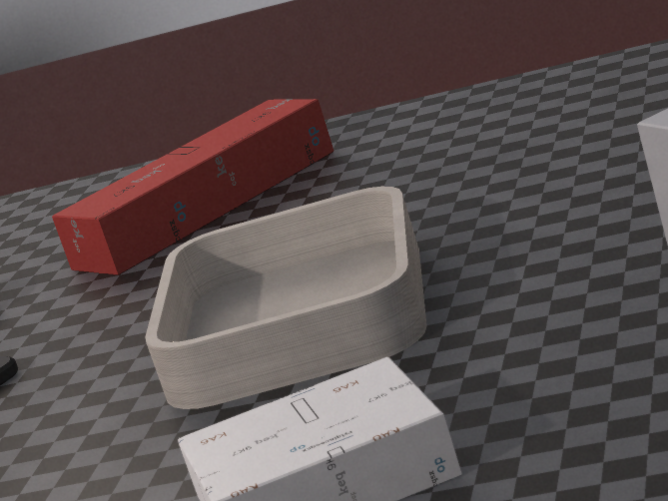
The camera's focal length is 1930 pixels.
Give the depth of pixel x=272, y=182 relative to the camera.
1194 mm
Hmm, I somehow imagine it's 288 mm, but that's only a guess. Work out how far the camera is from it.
1194 mm
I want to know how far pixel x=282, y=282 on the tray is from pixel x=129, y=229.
144 mm
